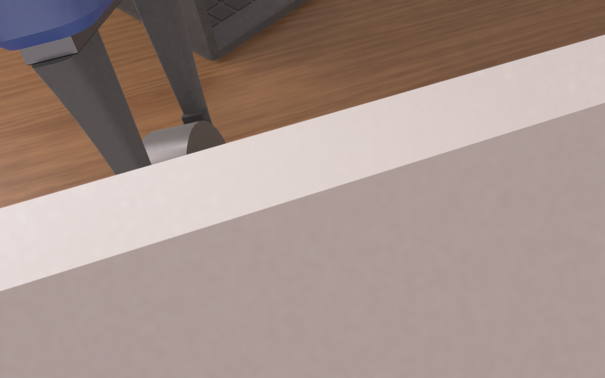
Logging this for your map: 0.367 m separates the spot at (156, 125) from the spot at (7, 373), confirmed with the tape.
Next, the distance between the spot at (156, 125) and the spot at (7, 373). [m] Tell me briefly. 0.367 m, as you mentioned.
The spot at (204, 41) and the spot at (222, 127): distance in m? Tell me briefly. 0.055 m
